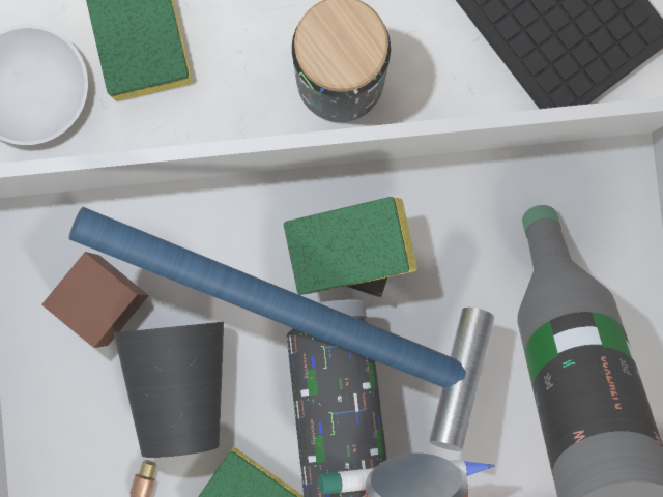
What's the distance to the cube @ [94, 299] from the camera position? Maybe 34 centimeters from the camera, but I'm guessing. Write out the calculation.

Actual size: about 6.5 cm
Edges: (66, 276), (125, 324)
Apparent size = sqrt((125 - 66)^2 + (324 - 276)^2) = 76 px
Focal length: about 1100 px
Distance from the camera = focal length * actual size / apparent size = 1100 * 6.5 / 76 = 94.1 cm
